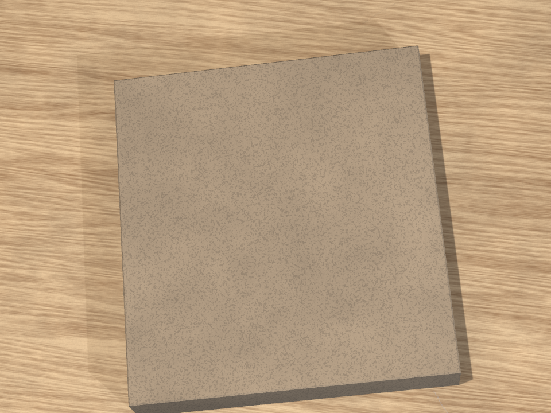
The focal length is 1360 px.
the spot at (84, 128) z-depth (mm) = 803
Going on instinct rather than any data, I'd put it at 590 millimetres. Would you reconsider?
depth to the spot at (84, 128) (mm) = 803
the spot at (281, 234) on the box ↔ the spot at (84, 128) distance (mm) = 148
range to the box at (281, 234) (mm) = 736
